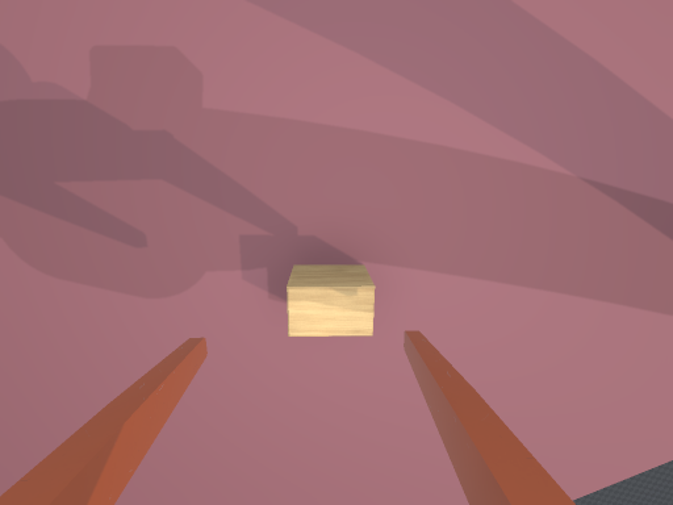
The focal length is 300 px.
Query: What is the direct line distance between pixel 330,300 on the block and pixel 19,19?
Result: 22.6 cm
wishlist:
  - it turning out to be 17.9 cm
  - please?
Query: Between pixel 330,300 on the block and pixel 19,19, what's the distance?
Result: 22.6 cm
